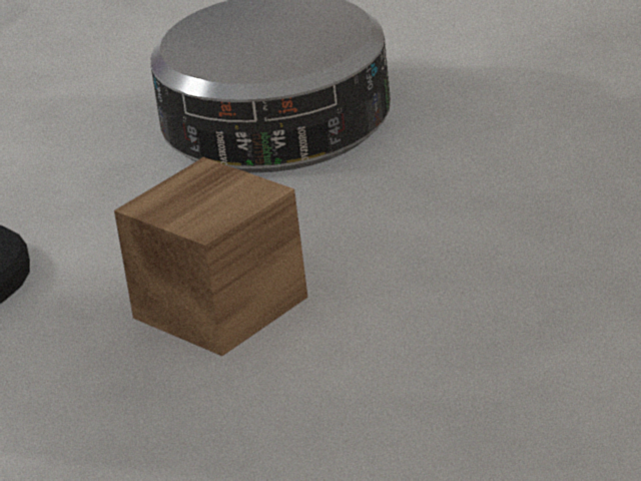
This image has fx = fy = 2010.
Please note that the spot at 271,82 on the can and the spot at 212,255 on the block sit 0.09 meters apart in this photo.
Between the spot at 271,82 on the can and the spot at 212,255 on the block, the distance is 0.09 meters.
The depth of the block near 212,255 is 0.47 meters.
